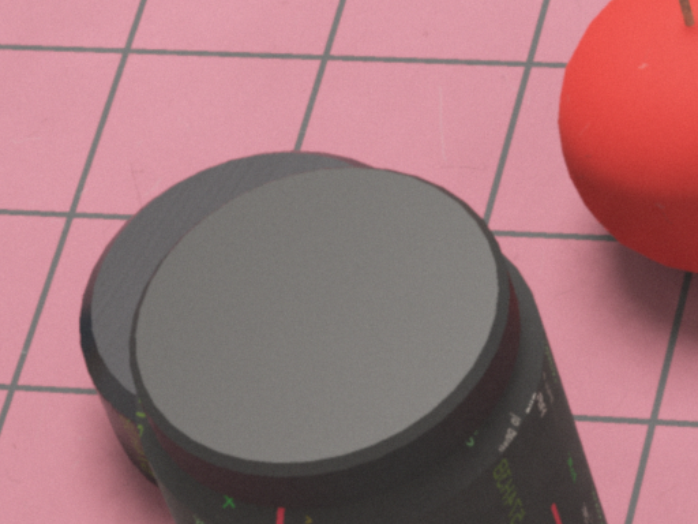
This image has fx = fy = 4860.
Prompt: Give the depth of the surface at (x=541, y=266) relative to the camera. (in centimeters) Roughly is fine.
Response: 113

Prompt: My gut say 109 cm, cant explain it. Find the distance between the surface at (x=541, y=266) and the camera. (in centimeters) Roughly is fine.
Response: 113

